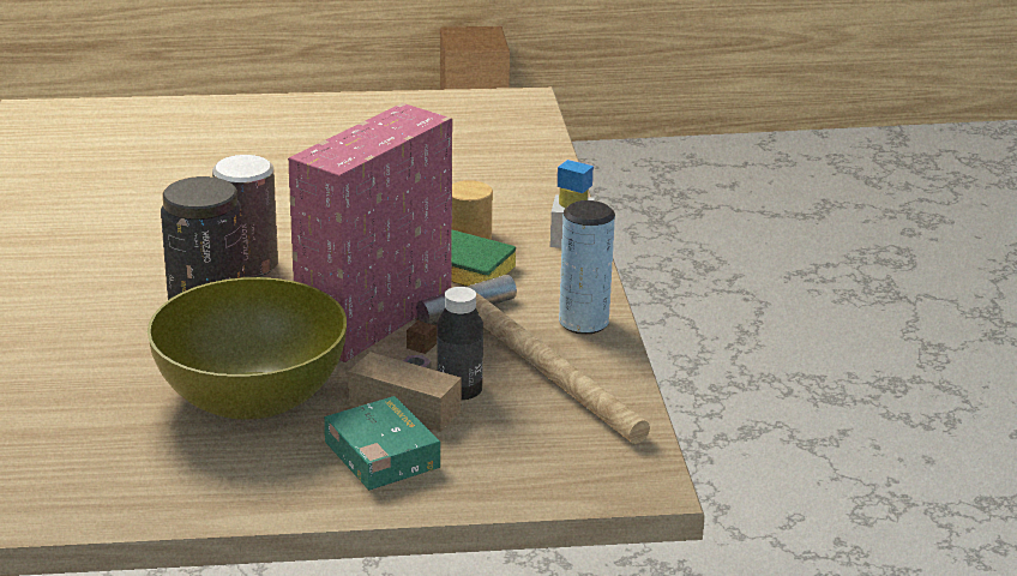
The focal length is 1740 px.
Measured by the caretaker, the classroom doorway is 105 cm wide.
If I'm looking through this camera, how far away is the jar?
About 177 cm.

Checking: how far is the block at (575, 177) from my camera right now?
Close to 196 cm.

